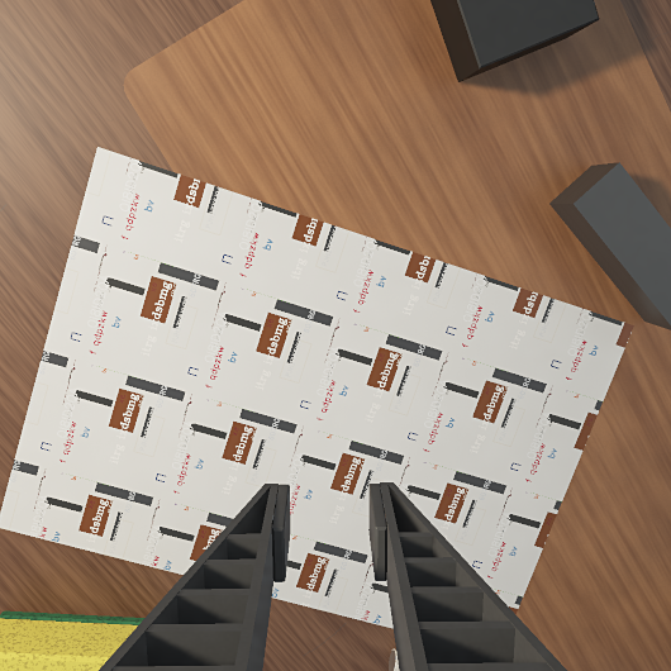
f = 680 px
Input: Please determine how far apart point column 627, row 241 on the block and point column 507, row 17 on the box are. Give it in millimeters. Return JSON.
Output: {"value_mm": 121}
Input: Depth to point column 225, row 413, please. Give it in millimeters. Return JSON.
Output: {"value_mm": 364}
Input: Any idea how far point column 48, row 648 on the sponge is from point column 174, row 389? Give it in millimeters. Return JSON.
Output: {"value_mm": 147}
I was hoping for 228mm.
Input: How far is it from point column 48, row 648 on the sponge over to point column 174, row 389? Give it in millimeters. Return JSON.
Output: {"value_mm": 147}
